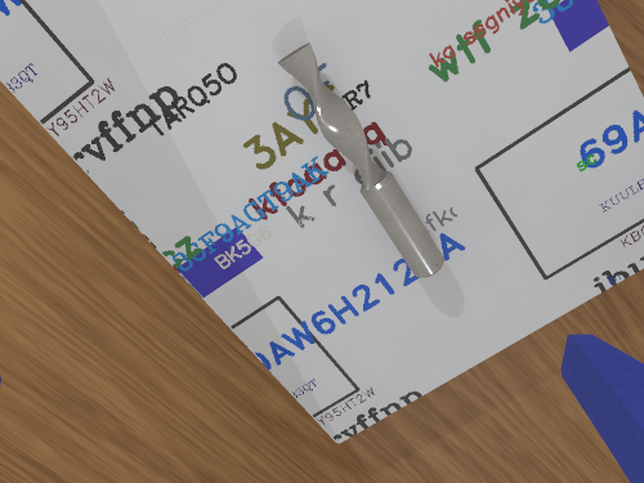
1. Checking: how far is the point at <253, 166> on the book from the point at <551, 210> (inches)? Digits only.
4
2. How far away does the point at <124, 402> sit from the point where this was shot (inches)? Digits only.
10.4
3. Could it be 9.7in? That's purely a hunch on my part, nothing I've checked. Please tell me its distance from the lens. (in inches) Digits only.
10.4
